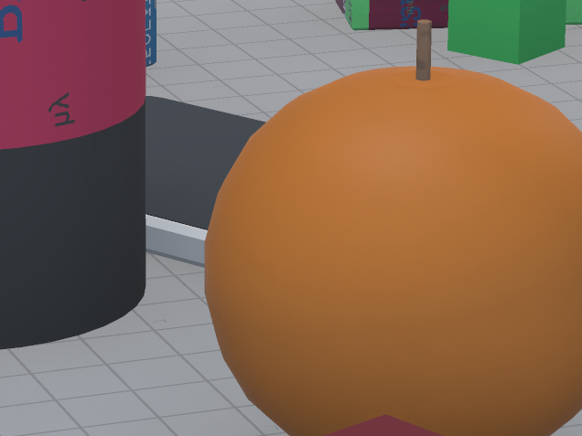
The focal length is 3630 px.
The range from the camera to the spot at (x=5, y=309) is 69 cm.
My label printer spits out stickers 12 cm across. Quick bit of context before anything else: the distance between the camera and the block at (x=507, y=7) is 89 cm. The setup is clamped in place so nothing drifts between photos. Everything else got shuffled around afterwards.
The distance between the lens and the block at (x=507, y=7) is 89 cm.
